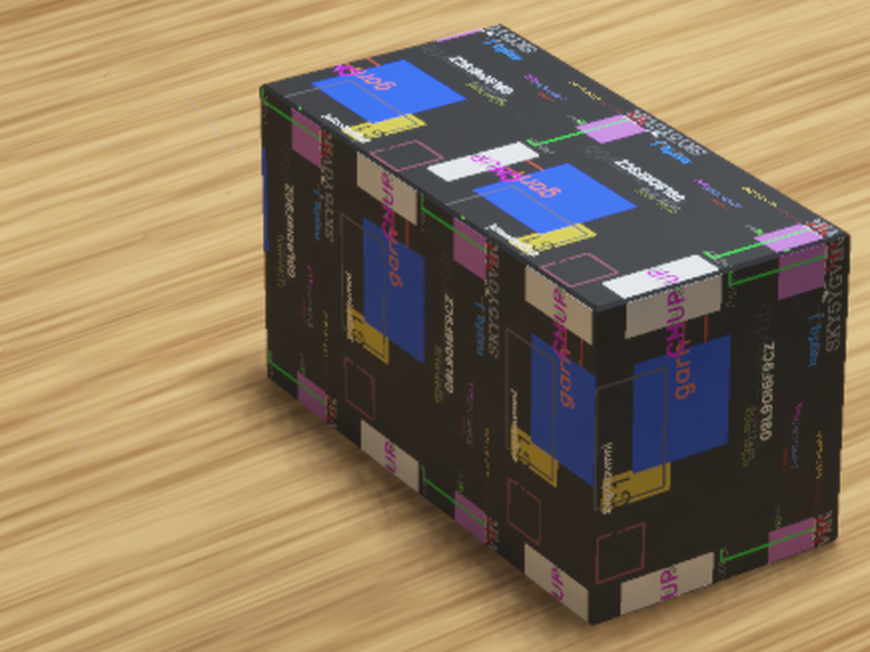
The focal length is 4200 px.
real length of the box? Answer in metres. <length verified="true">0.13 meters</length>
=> 0.13 metres
